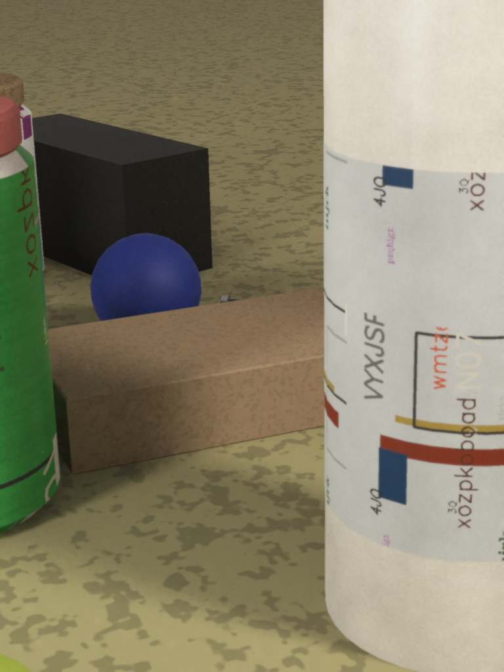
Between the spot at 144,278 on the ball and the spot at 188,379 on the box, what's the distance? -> I get 114 mm.
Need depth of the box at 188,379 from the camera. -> About 523 mm from the camera.
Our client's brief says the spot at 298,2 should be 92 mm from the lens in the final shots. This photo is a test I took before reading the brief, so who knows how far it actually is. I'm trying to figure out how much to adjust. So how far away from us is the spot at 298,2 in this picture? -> Around 2242 mm.
